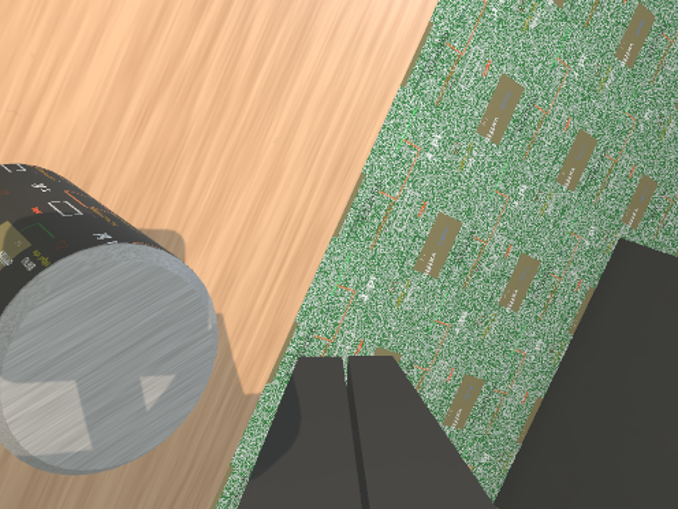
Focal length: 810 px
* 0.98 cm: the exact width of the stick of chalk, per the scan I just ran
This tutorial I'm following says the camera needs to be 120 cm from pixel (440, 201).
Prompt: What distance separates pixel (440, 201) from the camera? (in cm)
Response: 156.8

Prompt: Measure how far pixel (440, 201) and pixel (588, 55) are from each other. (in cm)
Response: 45.1

